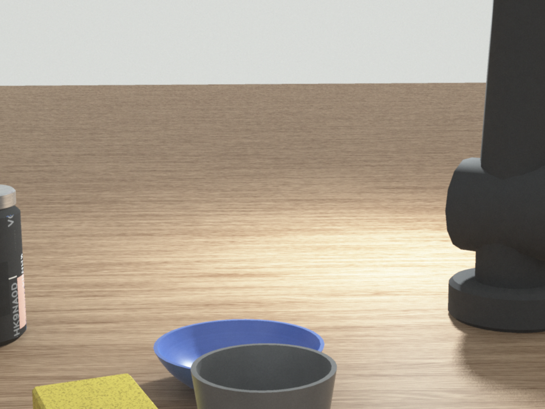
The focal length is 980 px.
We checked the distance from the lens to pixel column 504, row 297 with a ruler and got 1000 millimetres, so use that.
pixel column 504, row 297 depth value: 1000 millimetres.
